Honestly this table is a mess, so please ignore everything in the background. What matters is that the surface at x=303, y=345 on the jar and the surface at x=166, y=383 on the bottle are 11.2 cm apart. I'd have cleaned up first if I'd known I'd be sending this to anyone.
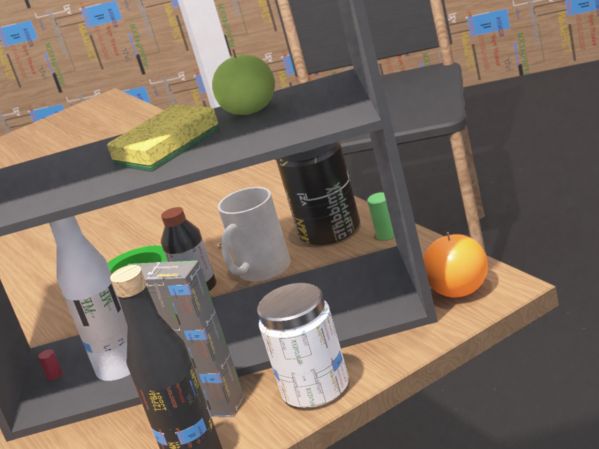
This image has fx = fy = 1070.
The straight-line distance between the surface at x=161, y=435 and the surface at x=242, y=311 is 22.1 cm.
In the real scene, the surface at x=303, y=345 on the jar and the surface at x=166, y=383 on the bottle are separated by 11.2 cm, point to point.
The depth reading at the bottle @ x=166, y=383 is 76.6 cm.
